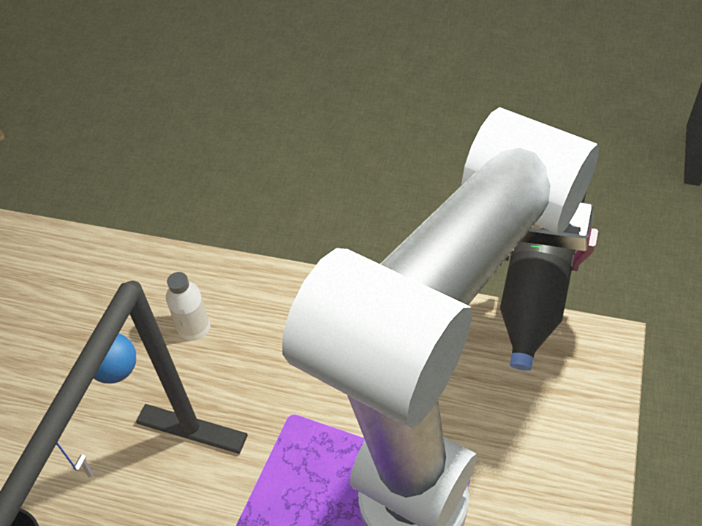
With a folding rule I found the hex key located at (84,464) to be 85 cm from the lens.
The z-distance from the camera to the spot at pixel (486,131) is 87 cm.
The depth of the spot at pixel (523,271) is 108 cm.
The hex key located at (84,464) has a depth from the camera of 85 cm.
